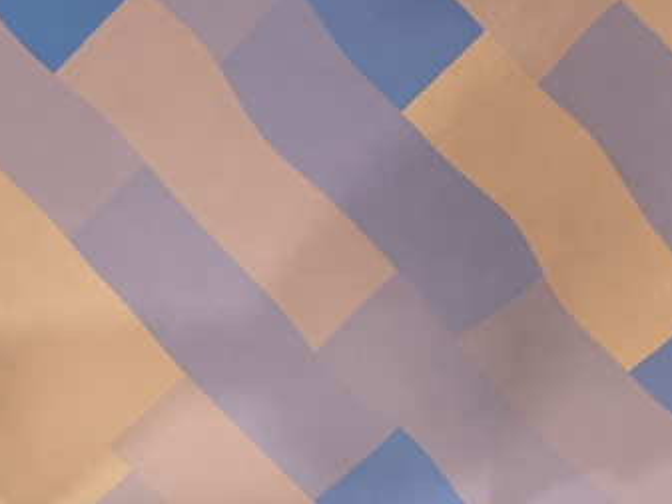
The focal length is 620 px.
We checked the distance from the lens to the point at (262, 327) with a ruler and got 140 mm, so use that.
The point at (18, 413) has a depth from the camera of 133 mm.
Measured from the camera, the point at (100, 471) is 135 mm away.
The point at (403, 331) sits 145 mm from the camera.
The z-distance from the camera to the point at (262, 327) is 140 mm.
